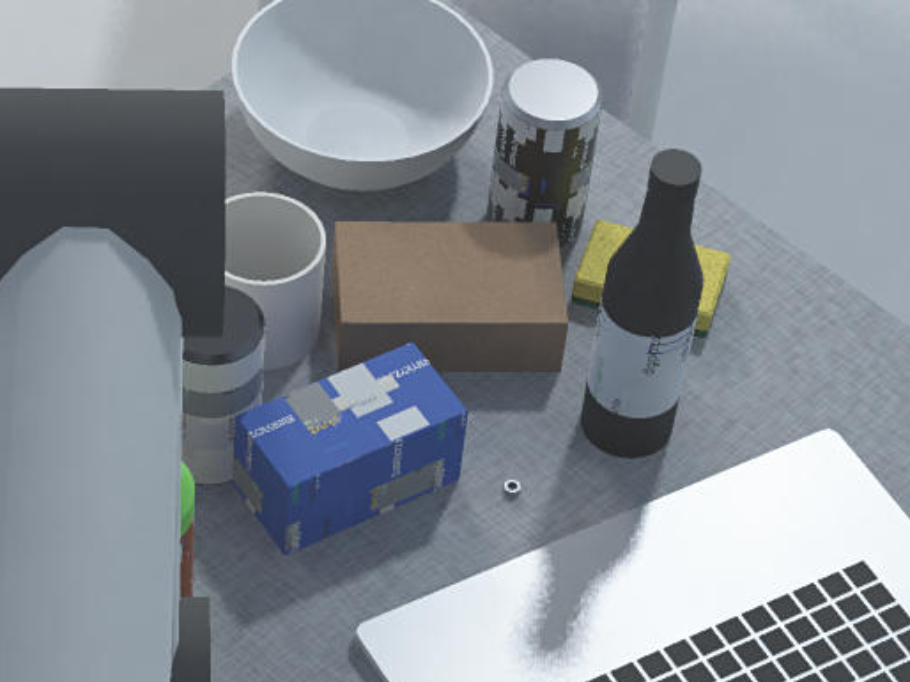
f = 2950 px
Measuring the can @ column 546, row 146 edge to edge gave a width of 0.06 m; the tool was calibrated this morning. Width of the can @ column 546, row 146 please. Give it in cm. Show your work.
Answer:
Actual size ≈ 6.0 cm, as given
So the width is 6.0 cm.
